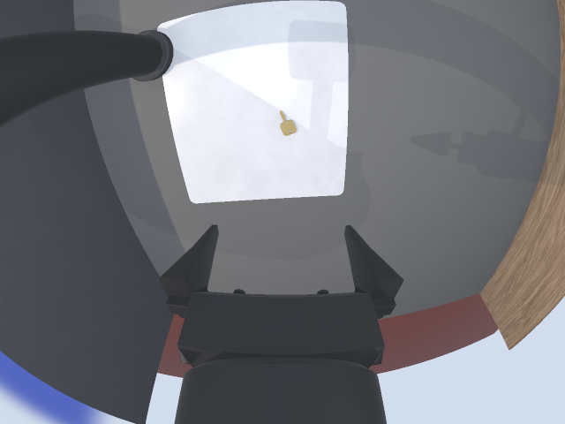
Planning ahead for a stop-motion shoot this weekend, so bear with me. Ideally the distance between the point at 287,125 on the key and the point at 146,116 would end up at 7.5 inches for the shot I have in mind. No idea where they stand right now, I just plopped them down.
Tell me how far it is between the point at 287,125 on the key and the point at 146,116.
Roughly 10 inches.
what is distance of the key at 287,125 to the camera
It's roughly 14.3 inches from the lens.
